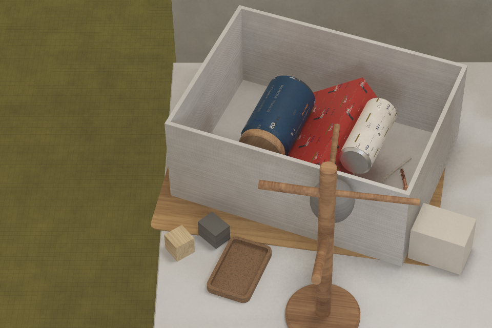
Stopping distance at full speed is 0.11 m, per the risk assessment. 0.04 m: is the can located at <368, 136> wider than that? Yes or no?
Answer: yes
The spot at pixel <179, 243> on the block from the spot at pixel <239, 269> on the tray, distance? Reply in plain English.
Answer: 0.1 m
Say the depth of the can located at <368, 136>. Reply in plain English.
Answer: Close to 2.15 m.
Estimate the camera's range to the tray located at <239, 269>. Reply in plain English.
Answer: Depth: 2.2 m.
